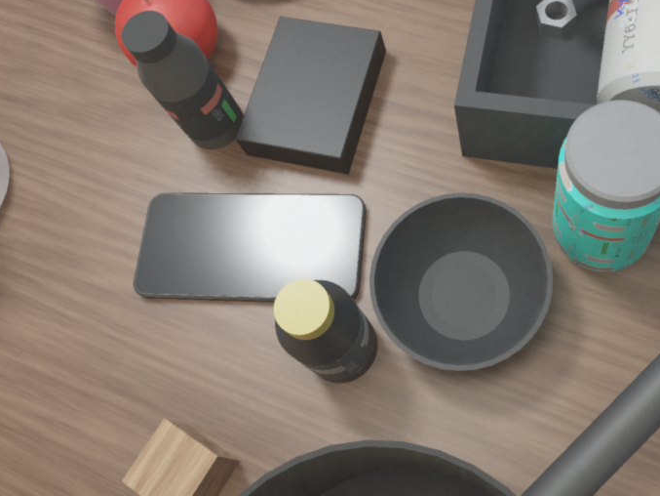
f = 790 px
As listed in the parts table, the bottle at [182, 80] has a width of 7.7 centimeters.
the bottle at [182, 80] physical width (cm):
7.7
